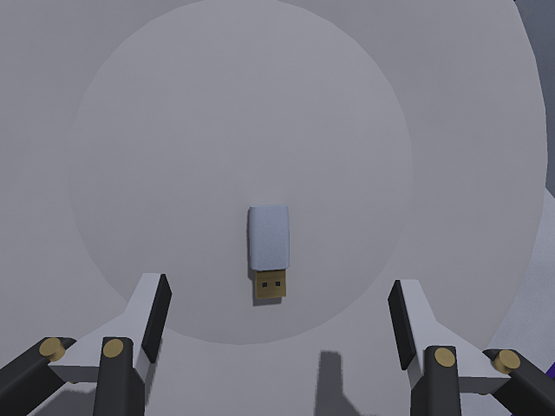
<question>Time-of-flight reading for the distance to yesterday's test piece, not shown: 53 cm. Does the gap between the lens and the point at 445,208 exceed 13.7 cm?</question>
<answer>yep</answer>
